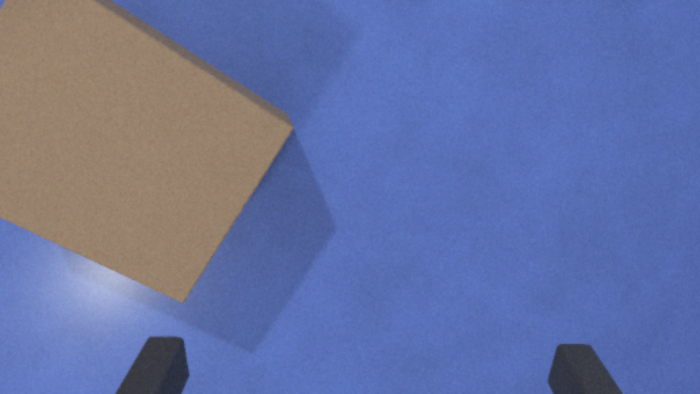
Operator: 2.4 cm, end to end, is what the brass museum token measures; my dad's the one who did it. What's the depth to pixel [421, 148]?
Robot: Approximately 30.7 cm.
